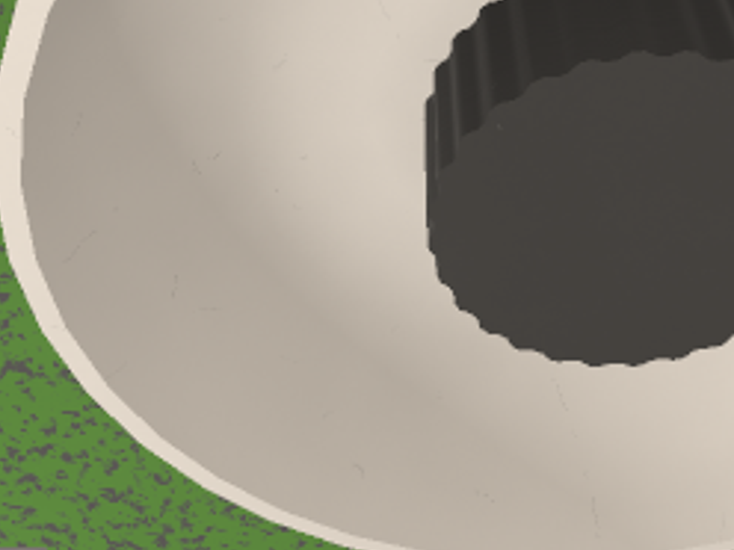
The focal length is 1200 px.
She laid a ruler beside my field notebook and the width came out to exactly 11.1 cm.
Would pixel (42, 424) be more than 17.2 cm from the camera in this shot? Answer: Yes.
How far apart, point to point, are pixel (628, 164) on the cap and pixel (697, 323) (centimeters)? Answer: Roughly 2.9 cm.
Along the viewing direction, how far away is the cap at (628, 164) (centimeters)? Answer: Roughly 13.5 cm.
